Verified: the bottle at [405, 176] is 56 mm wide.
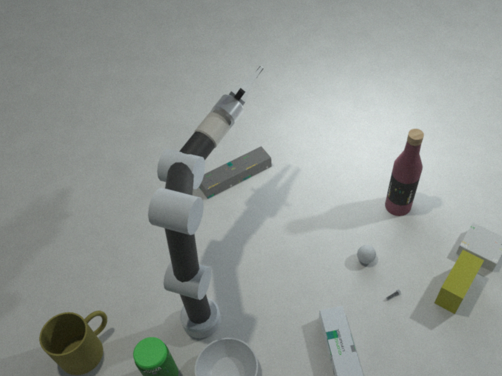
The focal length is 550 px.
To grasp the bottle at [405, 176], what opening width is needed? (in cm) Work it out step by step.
Actual span ≈ 5.6 cm (as stated)
So the width is 5.6 cm.
